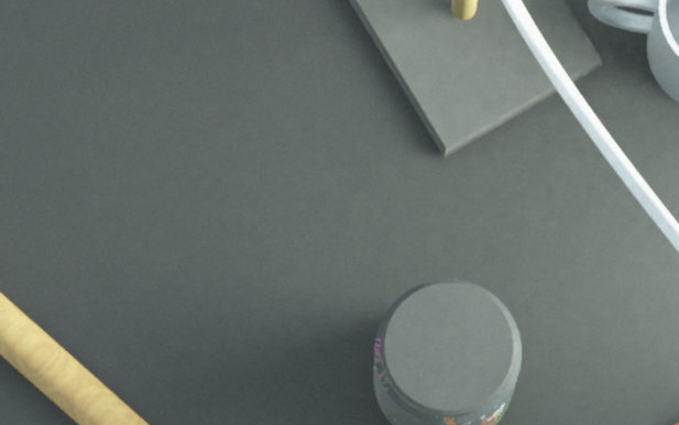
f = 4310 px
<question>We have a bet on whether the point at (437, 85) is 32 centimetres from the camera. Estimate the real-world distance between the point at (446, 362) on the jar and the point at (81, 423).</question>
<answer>22 centimetres.</answer>
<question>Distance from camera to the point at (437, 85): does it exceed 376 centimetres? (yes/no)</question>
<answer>No.</answer>
